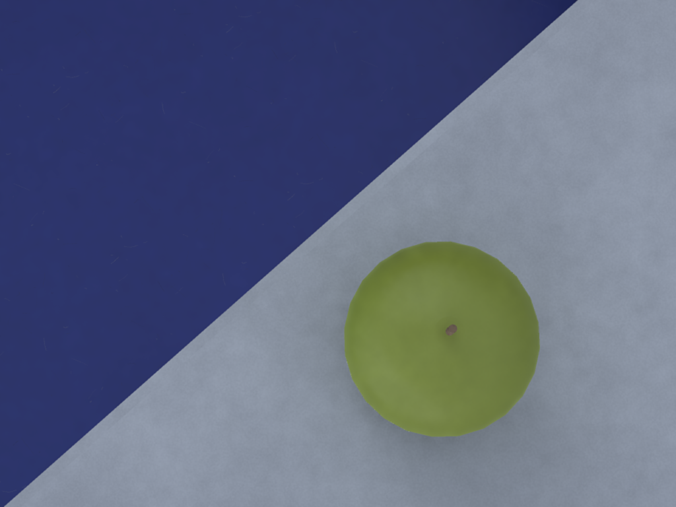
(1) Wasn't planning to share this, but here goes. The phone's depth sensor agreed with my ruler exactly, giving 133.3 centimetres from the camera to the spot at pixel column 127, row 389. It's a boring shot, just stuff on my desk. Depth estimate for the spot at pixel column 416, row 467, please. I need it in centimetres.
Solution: 52.4
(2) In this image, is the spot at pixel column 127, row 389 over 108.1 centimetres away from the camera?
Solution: yes
